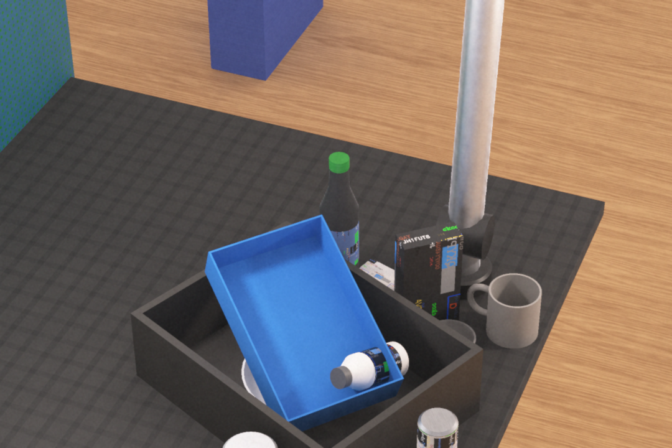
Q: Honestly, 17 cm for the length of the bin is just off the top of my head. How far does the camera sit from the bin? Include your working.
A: Real size ≈ 28.5 cm
Edge pixels: (262, 234), (345, 414)
Size in the image = √((345 - 262)² + (414 - 234)²) = 198 px
Focal length ≈ 1760 px
Depth = focal length × real size / size in the image = 1760 × 28.5 / 198 = 253.3 cm
